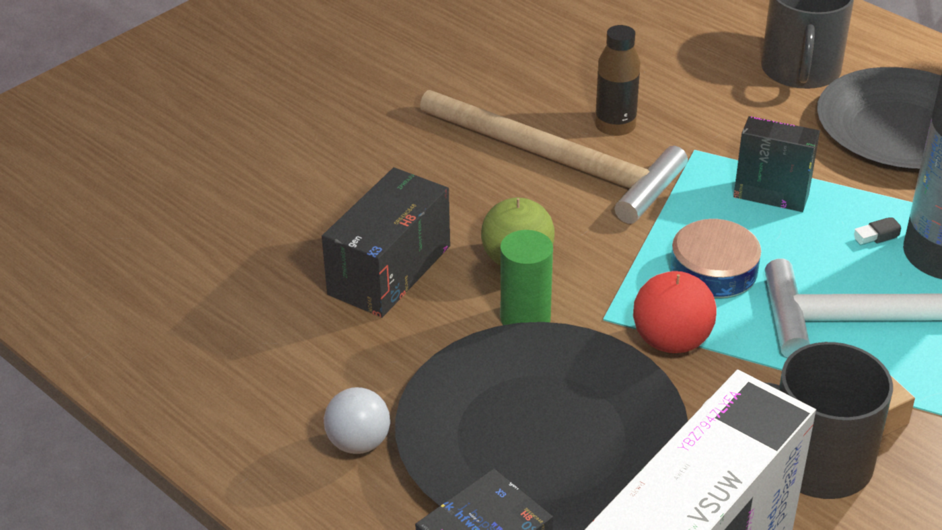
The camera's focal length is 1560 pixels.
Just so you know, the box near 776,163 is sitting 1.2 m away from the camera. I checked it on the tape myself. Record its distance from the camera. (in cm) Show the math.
Distance = 120.0 cm (from the question)
So the depth is 120.0 cm.
